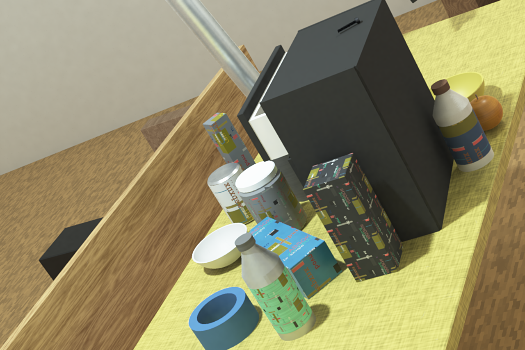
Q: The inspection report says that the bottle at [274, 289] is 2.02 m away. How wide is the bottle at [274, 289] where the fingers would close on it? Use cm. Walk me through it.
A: Distance = 202.0 cm (given)
Edge pixels: (254, 296), (289, 274)
Size in the image = √((289 - 254)² + (296 - 274)²) = 41 px
Focal length ≈ 980 px
Physical size = distance × size in the image / focal length = 202.0 × 41 / 980 = 8.5 cm
